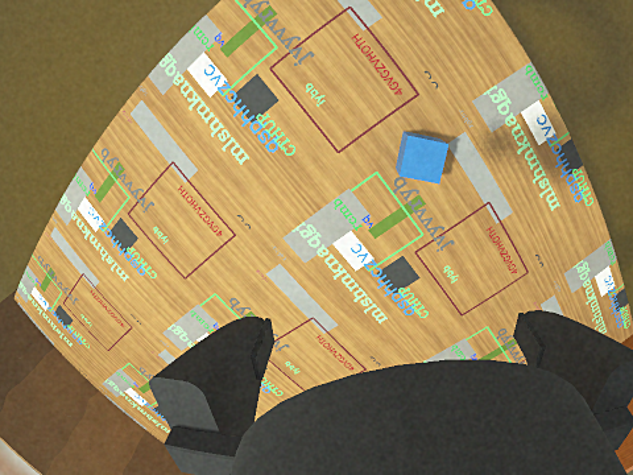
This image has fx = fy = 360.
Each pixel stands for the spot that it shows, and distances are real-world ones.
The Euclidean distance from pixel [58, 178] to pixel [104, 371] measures 119.3 centimetres.
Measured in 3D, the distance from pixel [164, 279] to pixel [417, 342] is 36.4 centimetres.
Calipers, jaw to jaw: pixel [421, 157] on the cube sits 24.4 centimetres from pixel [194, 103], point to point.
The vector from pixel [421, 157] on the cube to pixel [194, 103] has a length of 24.4 centimetres.
